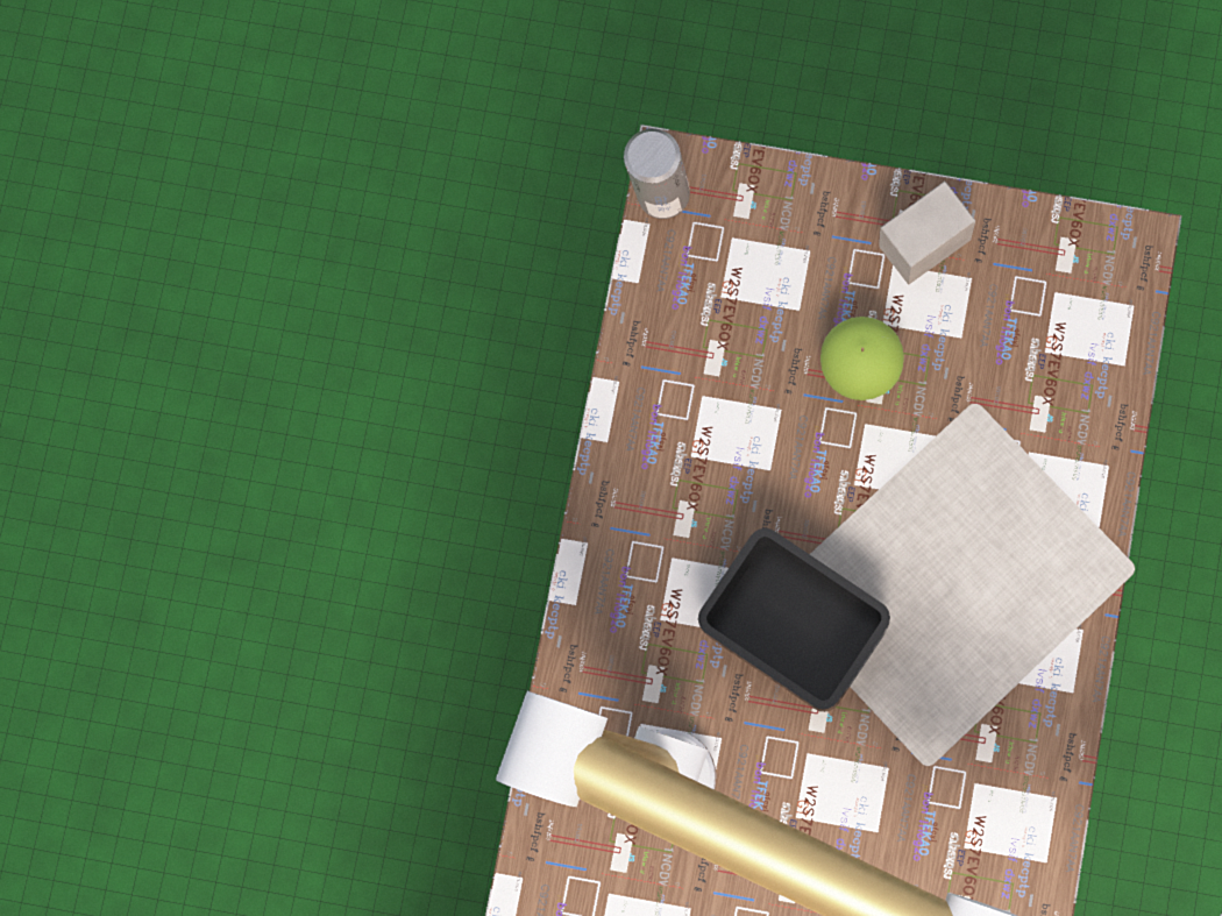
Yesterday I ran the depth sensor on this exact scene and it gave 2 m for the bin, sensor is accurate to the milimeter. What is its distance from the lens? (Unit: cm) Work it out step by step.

Depth ~ 200.0 cm (as stated)
No estimate is needed, so the answer is 200.0 cm.
